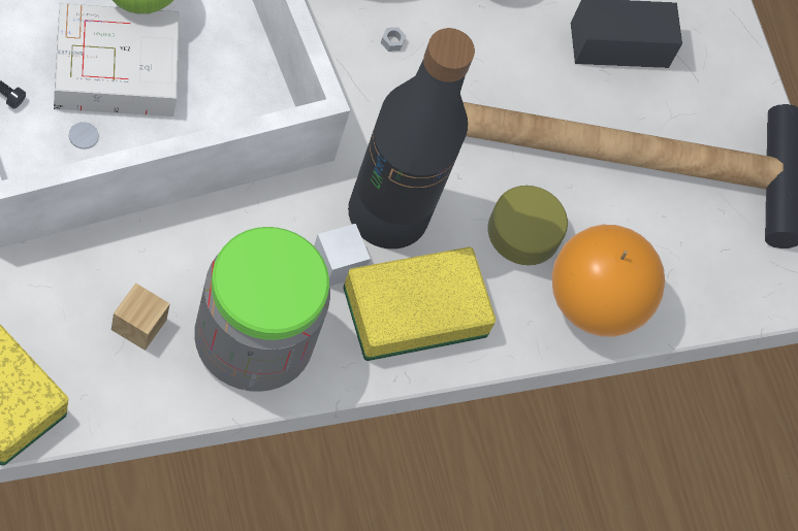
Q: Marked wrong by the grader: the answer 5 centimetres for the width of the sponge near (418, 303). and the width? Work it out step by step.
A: Depth ~ 150.7 cm
Edge pixels: (410, 258), (428, 349)
Span in the image = sqrt((428 - 410)**2 + (349 - 258)**2) = 93 px
Focal length ~ 2150 px
Real span = depth * span in the image / focal length = 150.7 * 93 / 2150 = 6.5 cm
